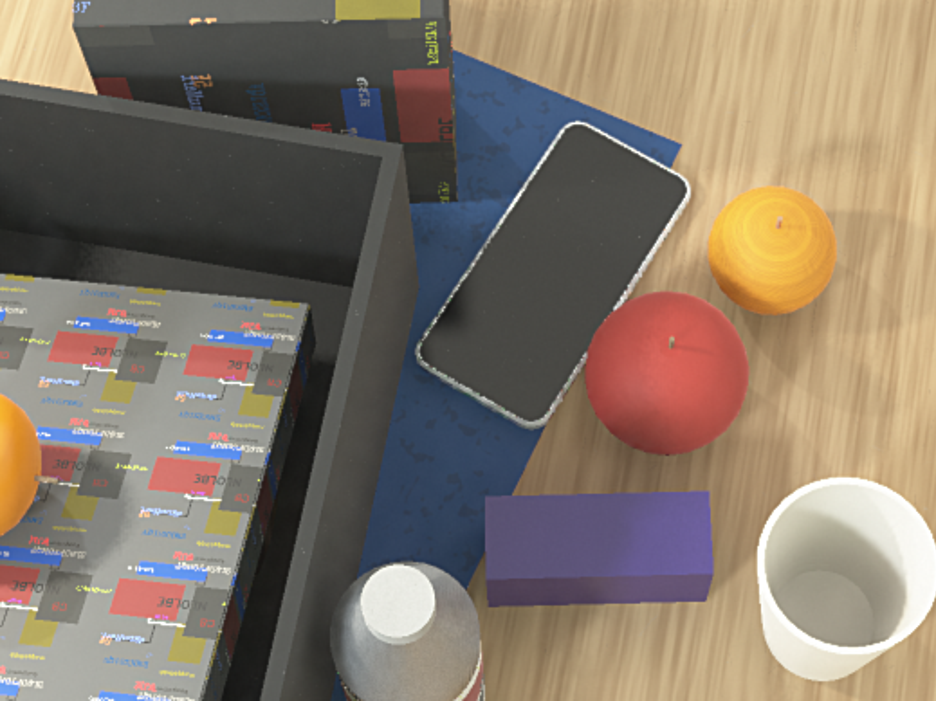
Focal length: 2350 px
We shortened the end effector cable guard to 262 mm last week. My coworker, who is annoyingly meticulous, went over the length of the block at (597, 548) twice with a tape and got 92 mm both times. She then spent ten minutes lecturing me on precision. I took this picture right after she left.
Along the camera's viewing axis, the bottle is 827 mm out.
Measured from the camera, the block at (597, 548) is 960 mm away.
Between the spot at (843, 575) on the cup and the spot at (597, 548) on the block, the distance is 113 mm.
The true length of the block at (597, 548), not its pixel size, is 92 mm.
